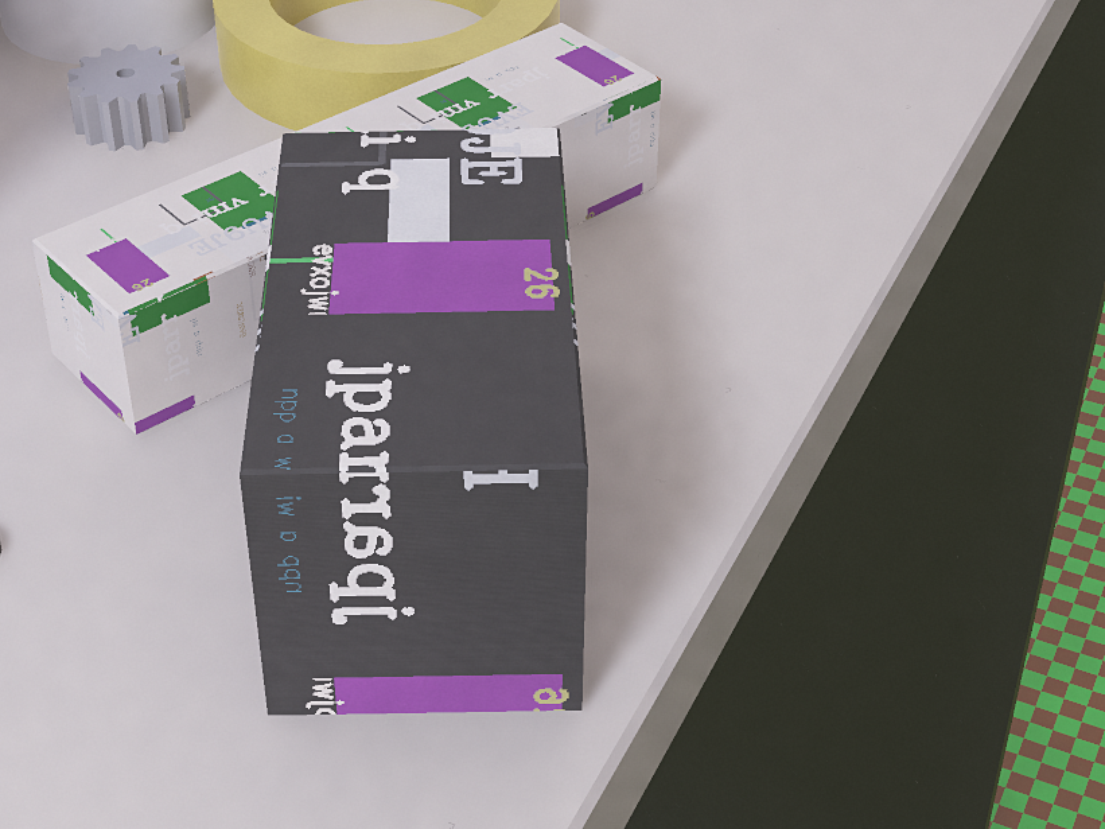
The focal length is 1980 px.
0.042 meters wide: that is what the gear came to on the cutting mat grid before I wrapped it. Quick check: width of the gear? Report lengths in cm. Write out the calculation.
True span = 4.2 cm, as given
Answer: 4.2 cm
